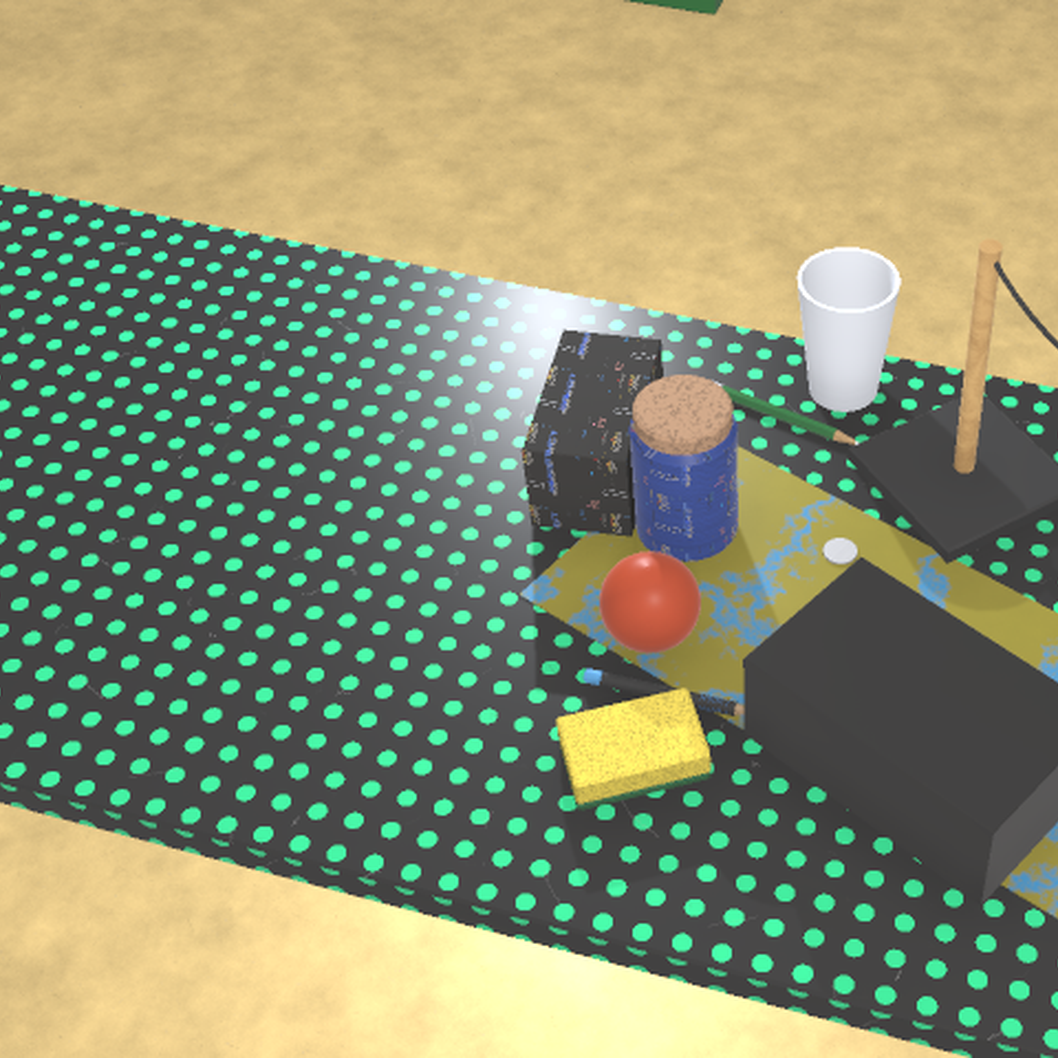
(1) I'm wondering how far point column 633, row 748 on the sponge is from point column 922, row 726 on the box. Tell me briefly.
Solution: It comes to 182 millimeters.
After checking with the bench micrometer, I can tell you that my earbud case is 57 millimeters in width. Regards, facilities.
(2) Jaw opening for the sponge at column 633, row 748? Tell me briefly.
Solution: Probably around 58 millimeters.
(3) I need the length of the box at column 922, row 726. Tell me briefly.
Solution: My estimate is 202 millimeters.
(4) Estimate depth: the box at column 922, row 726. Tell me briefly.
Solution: 1043 millimeters or so.
